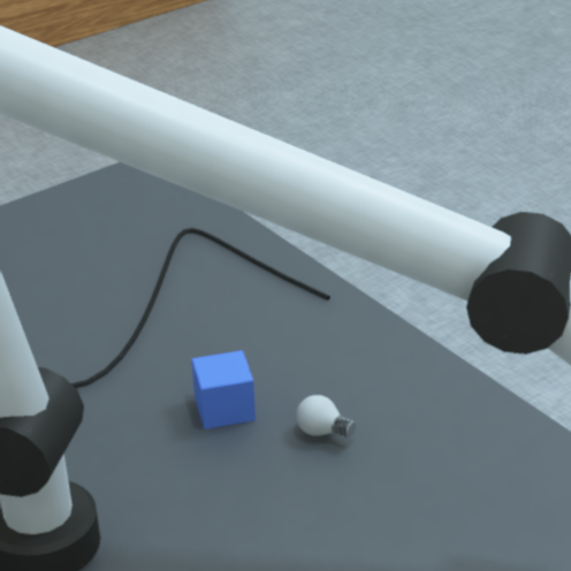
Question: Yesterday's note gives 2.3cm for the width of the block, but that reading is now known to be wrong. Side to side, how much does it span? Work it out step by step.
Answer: Distance from the camera ≈ 116.6 cm
Edges: (195, 394), (252, 385)
Size in pixels = √((252 - 195)² + (394 - 385)²) = 58 px
Focal length ≈ 1510 px
True size = distance from the camera · size in pixels / focal length = 116.6 · 58 / 1510 = 4.5 cm
